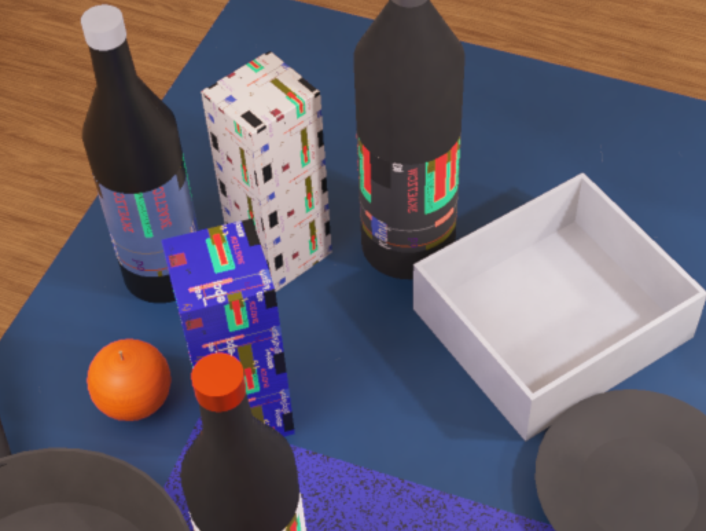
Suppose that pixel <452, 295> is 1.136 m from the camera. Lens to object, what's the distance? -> 1.136 m
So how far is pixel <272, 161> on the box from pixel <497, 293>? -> Approximately 0.252 m
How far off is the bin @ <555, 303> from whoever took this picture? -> Approximately 1.127 m
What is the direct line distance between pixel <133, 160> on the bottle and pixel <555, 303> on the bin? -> Approximately 0.396 m
